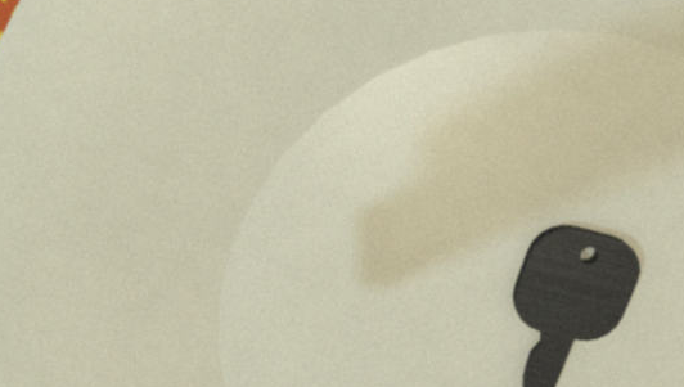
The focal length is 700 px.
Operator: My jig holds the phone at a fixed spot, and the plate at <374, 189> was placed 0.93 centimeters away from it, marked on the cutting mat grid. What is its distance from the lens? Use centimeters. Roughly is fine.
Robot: 0.93 centimeters can't be right. It looks like about 15 centimeters.
